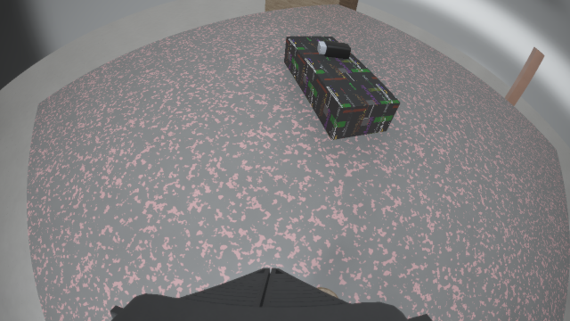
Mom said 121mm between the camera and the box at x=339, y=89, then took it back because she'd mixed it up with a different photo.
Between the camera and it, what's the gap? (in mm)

Roughly 264mm.

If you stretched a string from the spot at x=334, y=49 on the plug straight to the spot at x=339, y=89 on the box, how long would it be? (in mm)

About 88mm apart.

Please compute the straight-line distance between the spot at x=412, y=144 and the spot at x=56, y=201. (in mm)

About 489mm.

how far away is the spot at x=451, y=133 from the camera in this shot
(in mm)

Its depth is about 325mm.

